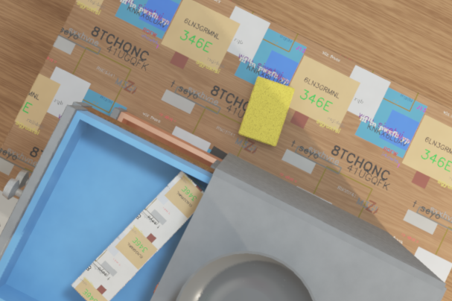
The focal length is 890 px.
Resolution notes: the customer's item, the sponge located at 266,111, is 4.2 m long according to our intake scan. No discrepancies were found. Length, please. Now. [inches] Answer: 4.2 m can't be right. It looks like about 4.2 inches.
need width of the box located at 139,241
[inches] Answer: 1.9 inches wide.
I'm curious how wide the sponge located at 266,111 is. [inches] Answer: Roughly 2.7 inches.
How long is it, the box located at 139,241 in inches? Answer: Approximately 8 inches.
